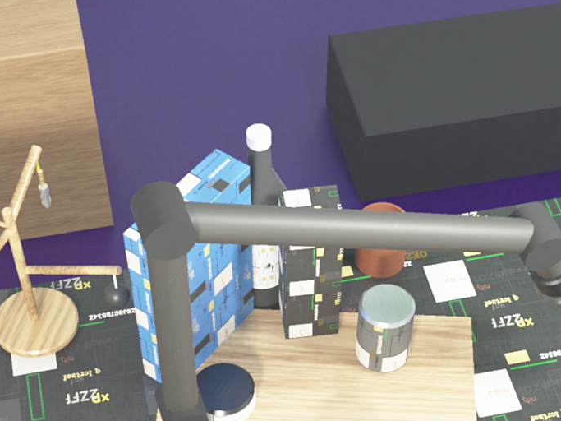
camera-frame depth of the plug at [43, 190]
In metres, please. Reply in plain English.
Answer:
1.63 metres from the camera.
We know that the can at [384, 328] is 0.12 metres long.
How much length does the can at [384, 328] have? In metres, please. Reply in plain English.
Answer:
0.12 metres, going by the figure you gave.
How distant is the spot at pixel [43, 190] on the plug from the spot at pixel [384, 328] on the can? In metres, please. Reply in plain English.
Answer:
I get 0.46 metres.
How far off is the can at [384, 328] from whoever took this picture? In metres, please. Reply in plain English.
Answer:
The depth is 1.54 metres.
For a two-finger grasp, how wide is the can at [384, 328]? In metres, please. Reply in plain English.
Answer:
0.07 metres wide.
